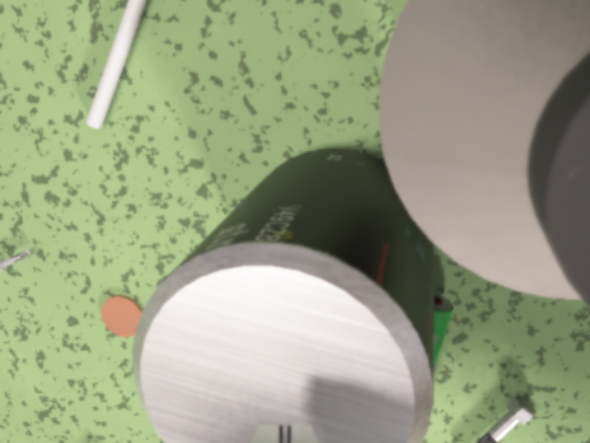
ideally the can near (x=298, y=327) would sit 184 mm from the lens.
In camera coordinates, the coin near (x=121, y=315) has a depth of 279 mm.
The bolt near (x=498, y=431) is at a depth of 253 mm.
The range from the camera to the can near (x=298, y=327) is 140 mm.
